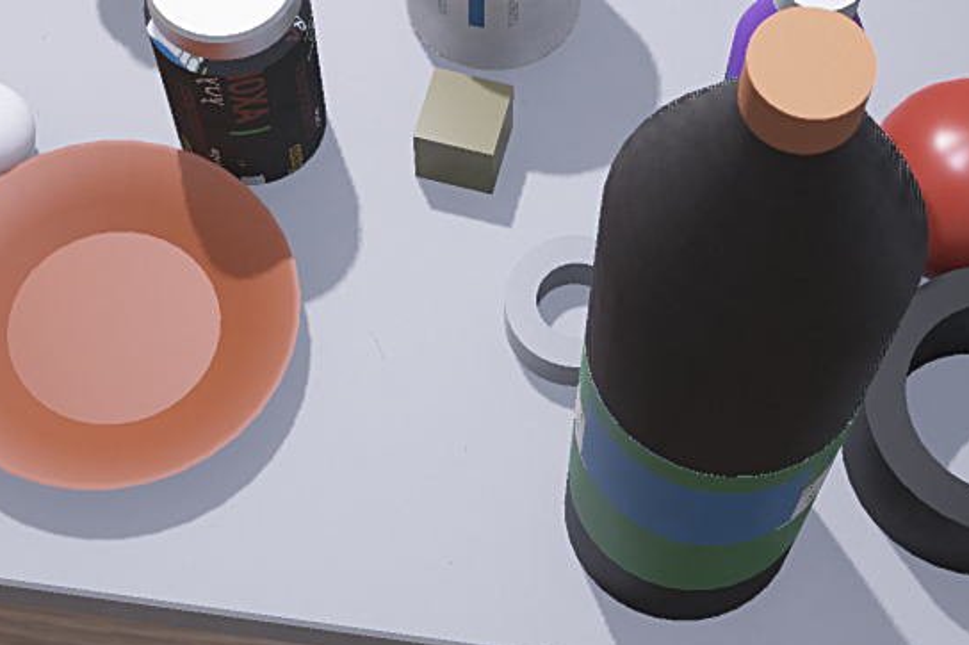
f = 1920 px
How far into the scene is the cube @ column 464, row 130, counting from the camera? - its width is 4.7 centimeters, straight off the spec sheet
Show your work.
Real span = 4.7 cm (given)
Edges: (418, 120), (507, 141)
Span in pixels = sqrt((507 - 418)**2 + (141 - 120)**2) = 91 px
Distance = focal length * real span / span in pixels = 1920 * 4.7 / 91 = 99.2 cm
